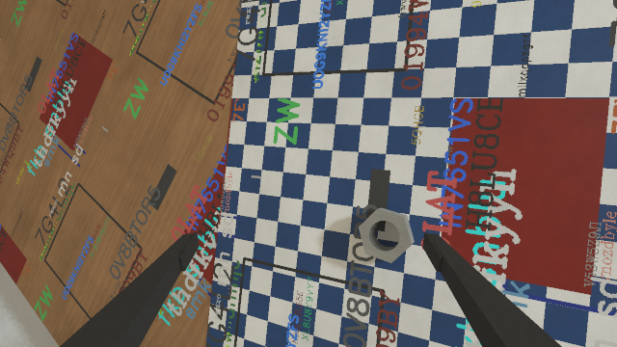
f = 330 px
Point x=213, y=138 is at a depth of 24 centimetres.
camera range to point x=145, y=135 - 27 centimetres.
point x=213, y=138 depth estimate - 24 centimetres.
